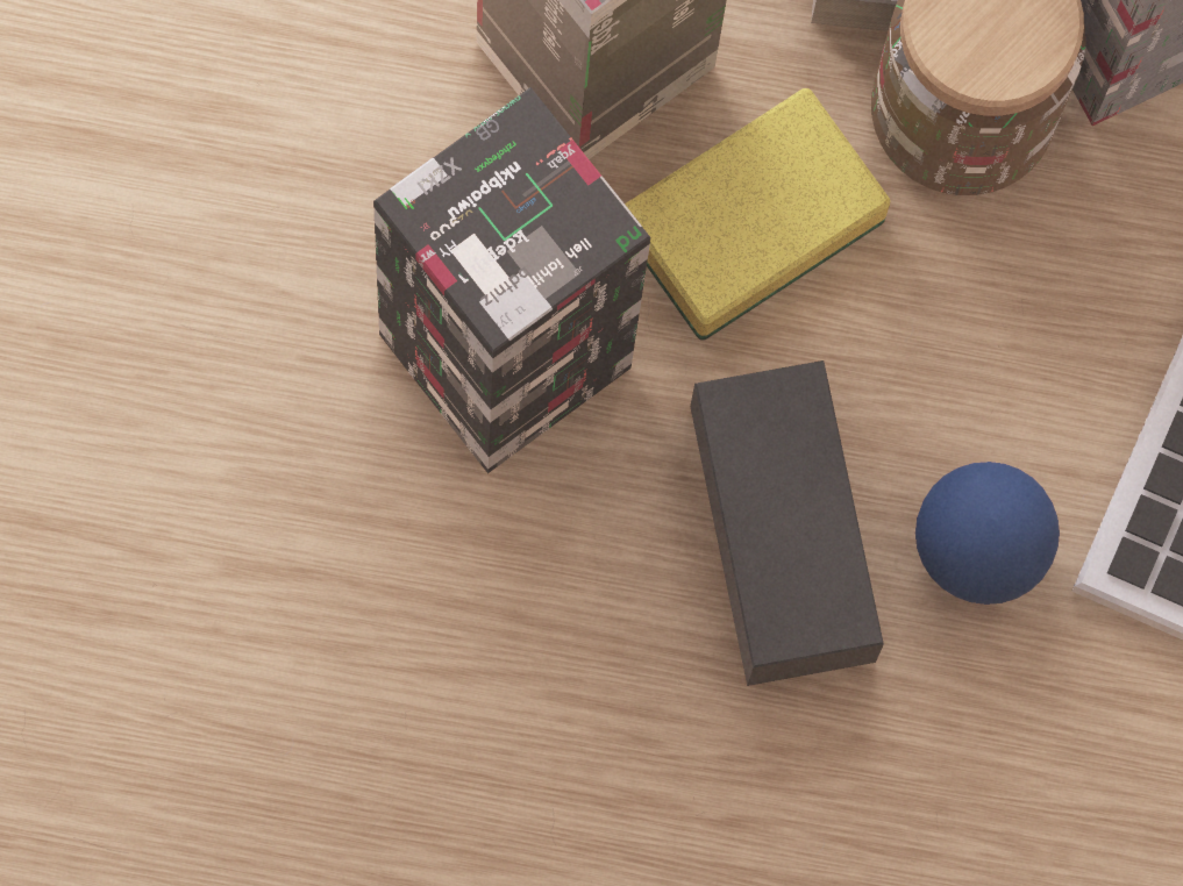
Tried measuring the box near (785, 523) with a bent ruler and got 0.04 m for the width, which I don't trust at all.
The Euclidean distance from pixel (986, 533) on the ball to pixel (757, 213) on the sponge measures 0.17 m.
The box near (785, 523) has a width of 0.06 m.
